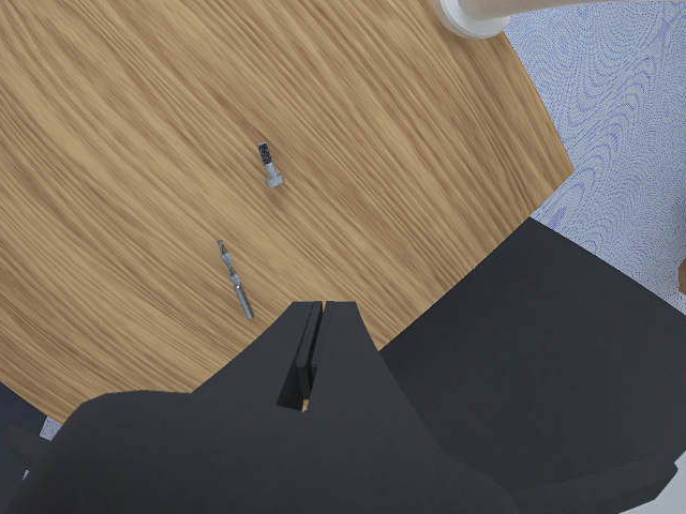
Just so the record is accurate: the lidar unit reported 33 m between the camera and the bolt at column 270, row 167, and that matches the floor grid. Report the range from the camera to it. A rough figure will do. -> It looks closer to 33 cm, so I'd double-check that 33 m.
